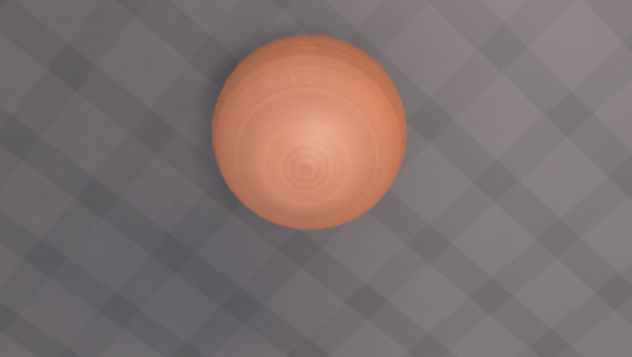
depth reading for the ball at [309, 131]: 0.235 m.
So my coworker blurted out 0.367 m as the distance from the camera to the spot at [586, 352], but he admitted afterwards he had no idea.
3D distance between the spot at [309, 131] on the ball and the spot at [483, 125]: 0.094 m.
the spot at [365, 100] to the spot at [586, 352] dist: 0.176 m.
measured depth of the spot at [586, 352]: 0.339 m.
